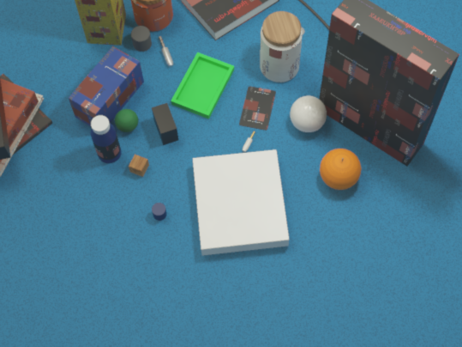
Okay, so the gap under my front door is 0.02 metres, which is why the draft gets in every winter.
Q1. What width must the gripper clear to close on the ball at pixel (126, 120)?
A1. roughly 0.04 metres

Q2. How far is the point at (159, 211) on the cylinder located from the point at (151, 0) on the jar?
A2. That's roughly 0.4 metres.

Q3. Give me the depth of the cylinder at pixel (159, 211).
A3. Approximately 1.52 metres.

